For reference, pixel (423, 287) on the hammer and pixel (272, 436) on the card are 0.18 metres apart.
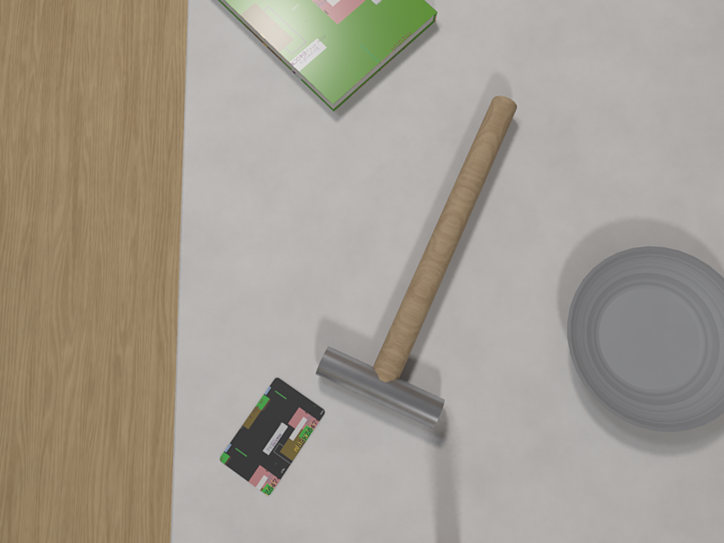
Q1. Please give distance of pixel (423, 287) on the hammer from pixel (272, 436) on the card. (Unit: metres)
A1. 0.18 metres, going by the figure you gave.

